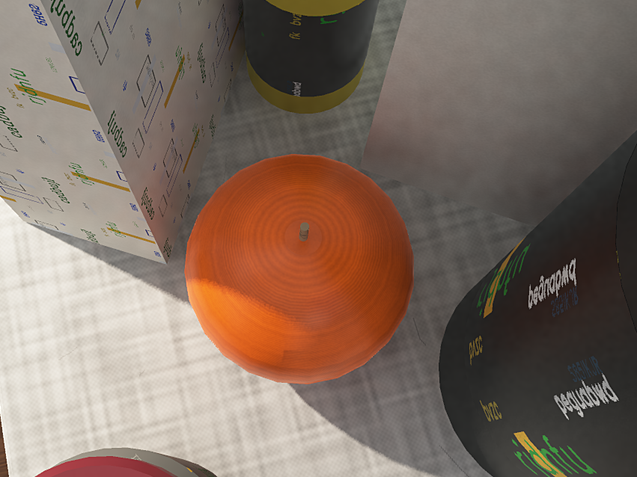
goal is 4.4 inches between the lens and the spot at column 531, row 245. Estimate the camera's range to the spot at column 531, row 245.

8 inches.

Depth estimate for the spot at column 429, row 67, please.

9 inches.

